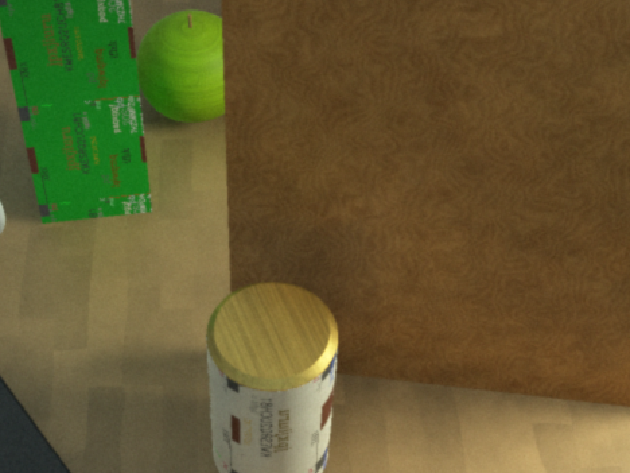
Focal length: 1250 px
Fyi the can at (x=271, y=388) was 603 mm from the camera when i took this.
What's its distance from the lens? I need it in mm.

603 mm

